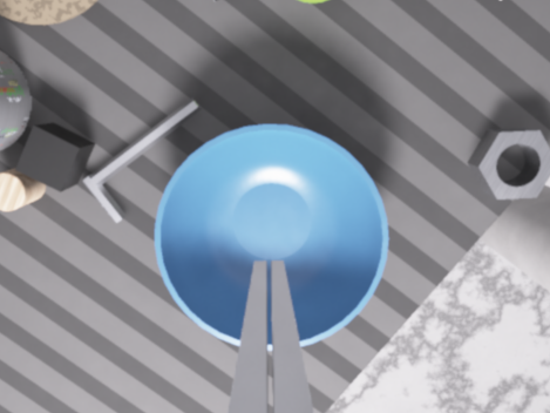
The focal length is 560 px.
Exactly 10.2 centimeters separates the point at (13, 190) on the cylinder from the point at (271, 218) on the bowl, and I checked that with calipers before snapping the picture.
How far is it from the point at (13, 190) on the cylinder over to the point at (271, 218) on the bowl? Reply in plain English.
10.2 centimeters, as you mentioned.
